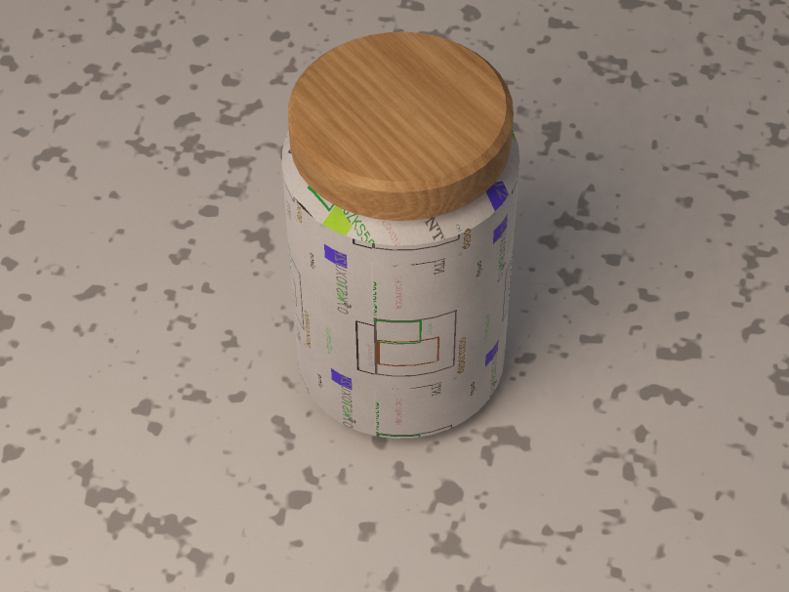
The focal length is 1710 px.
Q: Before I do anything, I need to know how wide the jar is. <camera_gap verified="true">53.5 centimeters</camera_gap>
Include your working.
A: Distance from the camera ≈ 53.5 cm (your figure)
Opposite edges: (287, 235), (513, 235)
Apparent size = 513 - 287 = 226 px
Physical size = distance from the camera · apparent size / focal length = 53.5 · 226 / 1710 = 7.1 cm
